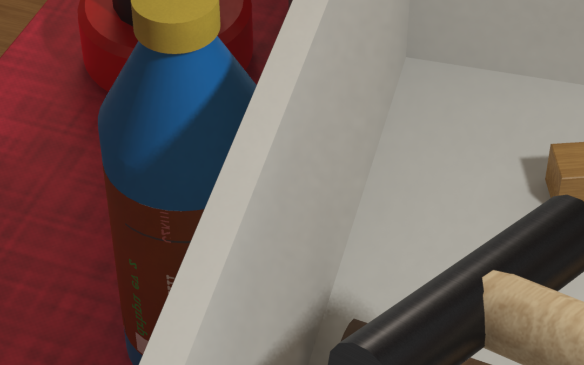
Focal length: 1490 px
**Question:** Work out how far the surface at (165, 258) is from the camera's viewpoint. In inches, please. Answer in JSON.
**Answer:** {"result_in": 21.7}

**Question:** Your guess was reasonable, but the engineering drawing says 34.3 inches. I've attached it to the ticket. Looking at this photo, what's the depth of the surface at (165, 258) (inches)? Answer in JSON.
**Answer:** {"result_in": 34.3}

